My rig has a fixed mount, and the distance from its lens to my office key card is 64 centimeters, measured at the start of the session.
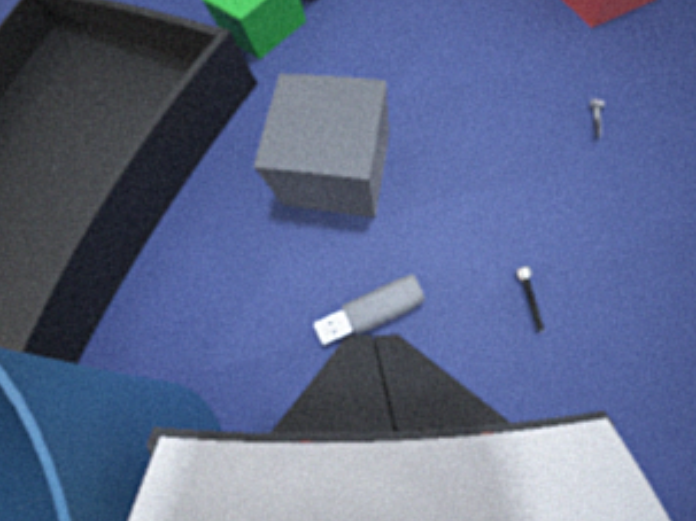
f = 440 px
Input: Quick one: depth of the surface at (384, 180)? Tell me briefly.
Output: Estimated at 17.8 centimeters.
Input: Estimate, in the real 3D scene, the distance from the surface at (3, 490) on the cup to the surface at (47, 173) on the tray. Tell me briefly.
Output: roughly 17.1 centimeters
